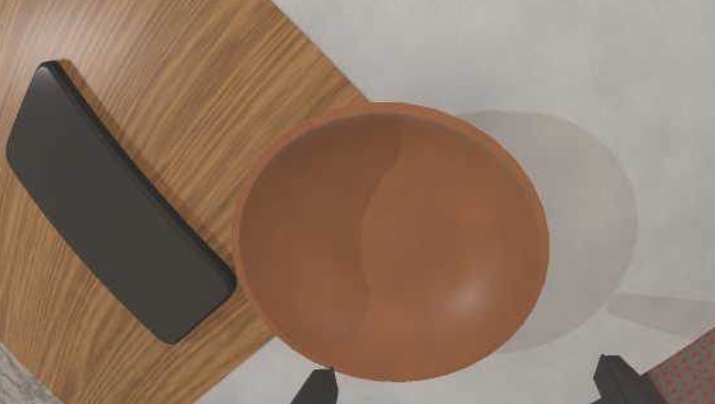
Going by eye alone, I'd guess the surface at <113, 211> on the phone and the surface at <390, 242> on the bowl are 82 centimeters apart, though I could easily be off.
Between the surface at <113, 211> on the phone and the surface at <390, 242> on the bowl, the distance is 12.6 centimeters.
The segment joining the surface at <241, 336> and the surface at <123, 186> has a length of 9.2 centimeters.
